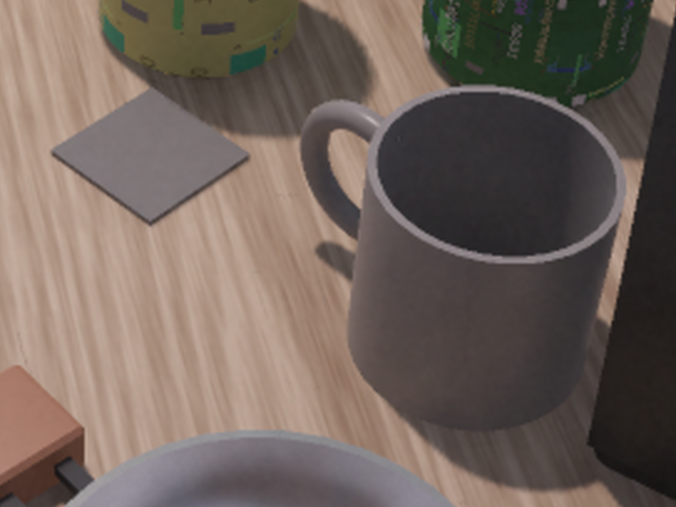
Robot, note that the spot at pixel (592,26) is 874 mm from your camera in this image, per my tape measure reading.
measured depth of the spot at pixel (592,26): 874 mm
